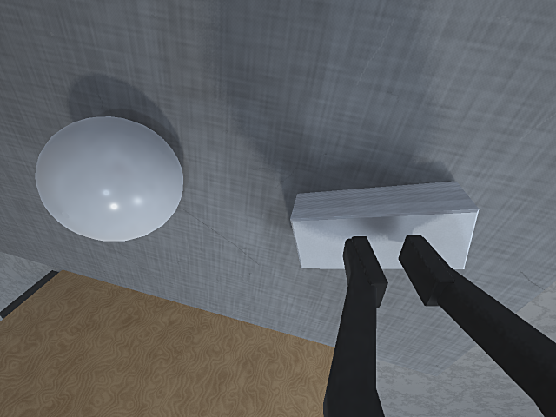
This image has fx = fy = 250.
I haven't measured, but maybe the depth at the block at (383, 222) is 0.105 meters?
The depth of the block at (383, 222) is 0.125 meters.
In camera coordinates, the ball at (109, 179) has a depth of 0.109 meters.
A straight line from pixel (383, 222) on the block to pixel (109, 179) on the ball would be 0.128 meters long.
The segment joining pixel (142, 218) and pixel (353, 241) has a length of 0.101 meters.
